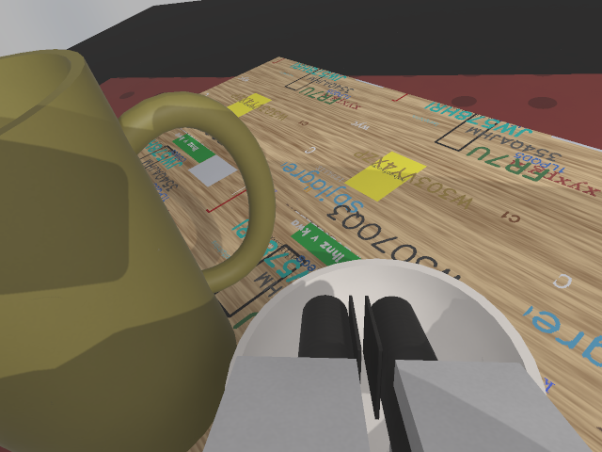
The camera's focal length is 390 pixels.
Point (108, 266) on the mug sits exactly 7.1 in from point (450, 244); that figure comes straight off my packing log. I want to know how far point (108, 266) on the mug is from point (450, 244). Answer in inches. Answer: 7.1 in
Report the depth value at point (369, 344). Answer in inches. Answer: about 4.9 in
